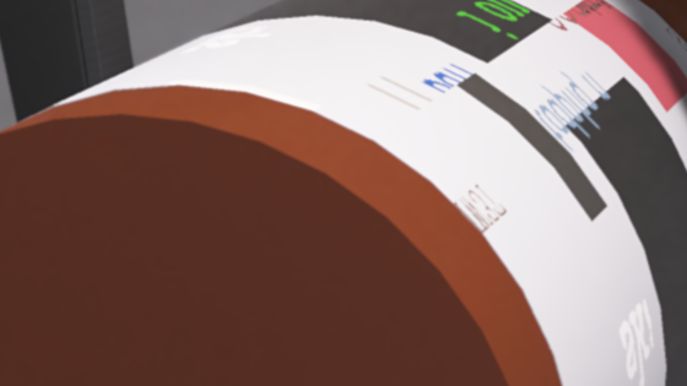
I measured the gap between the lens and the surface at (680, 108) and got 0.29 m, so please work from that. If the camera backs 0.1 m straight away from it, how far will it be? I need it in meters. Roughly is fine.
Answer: Going by the figure you gave, it's 0.39 m.
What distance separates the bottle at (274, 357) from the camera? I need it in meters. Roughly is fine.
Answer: The camera is 0.22 m from the bottle at (274, 357).
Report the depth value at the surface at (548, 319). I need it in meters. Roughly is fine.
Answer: 0.23 m from the camera.
